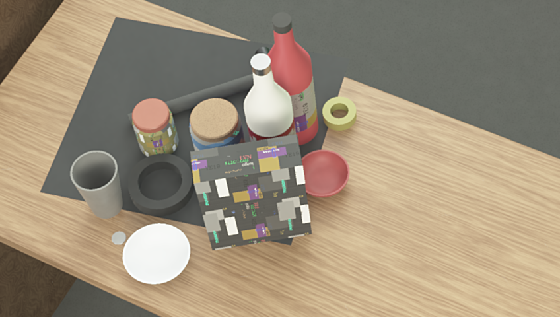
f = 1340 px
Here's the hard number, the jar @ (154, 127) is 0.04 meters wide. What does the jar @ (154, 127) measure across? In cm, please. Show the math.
True size ≈ 4.0 cm (your figure)
No estimate is needed, so the answer is 4.0 cm.
